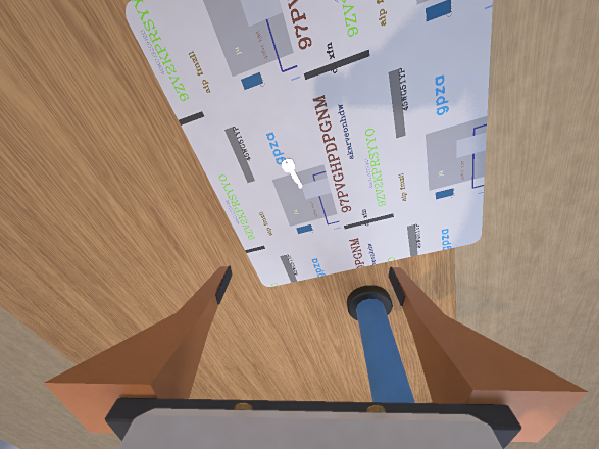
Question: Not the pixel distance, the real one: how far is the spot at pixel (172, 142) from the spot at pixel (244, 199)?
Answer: roughly 13.2 cm

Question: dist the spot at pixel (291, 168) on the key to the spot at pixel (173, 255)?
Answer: roughly 28.8 cm

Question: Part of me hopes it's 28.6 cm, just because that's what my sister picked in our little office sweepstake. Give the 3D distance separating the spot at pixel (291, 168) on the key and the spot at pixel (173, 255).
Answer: roughly 28.8 cm

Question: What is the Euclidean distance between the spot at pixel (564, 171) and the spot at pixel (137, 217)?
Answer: roughly 167.6 cm

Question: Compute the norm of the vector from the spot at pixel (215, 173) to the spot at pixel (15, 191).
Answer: roughly 35.2 cm

